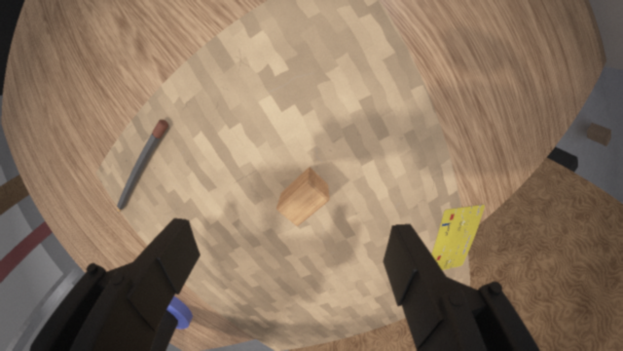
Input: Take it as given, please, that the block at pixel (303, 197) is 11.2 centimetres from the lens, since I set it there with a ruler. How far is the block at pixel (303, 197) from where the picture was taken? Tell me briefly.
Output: That's 11.2 centimetres.
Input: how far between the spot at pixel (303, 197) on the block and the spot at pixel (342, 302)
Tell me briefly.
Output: It comes to 12.7 centimetres.
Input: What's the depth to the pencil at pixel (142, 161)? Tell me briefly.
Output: That's 12.2 centimetres.
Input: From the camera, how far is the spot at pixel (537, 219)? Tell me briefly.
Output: The depth is 27.1 centimetres.
